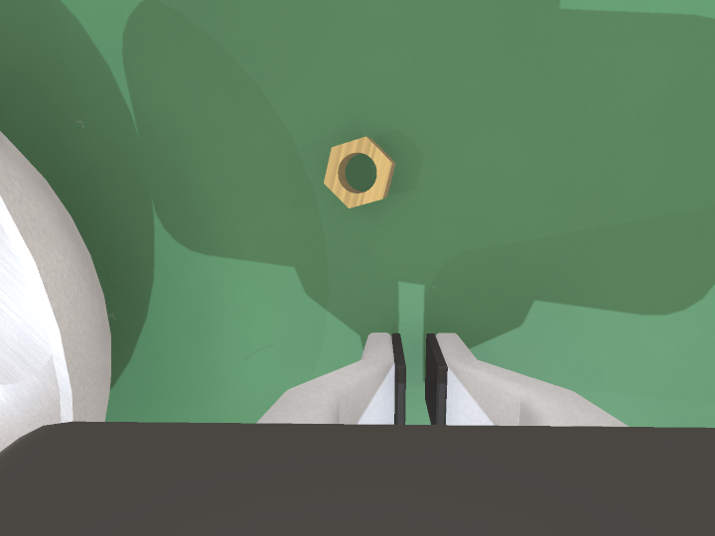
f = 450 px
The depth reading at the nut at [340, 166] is 11.7 centimetres.
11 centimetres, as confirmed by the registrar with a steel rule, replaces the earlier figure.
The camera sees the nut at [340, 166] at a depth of 11 centimetres.
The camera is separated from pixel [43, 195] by 9.7 centimetres.
